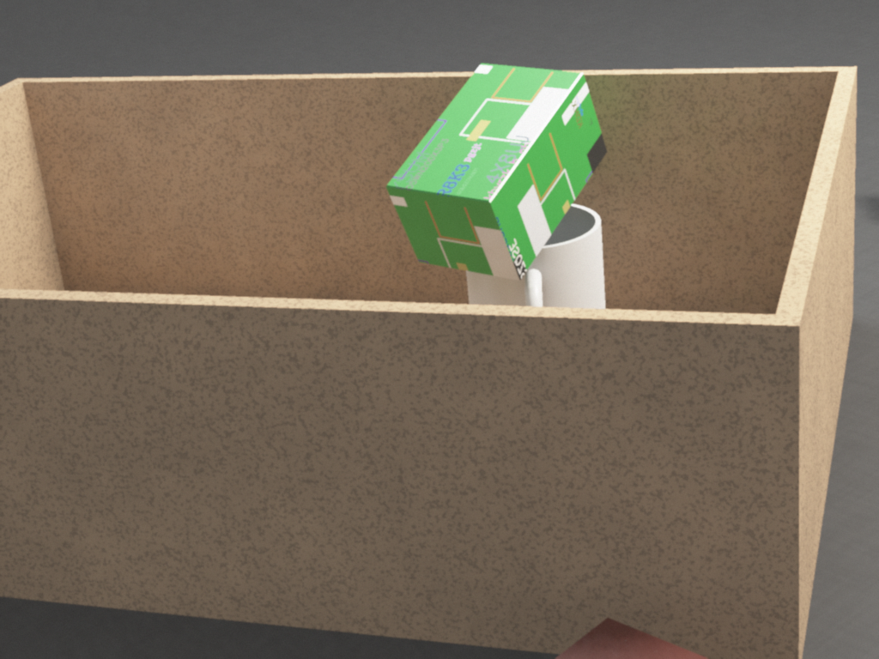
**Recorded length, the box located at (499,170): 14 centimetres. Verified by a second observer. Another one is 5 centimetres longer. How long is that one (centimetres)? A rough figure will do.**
Going by the figure you gave, it's 19 centimetres.

